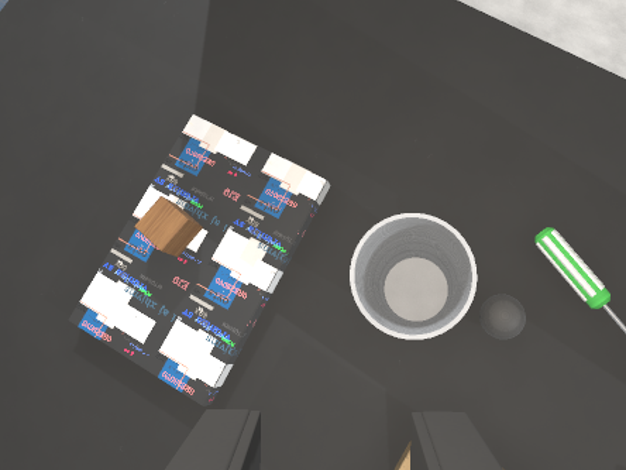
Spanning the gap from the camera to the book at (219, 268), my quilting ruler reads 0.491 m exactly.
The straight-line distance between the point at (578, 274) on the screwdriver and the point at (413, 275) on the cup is 0.127 m.
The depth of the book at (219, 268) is 0.491 m.
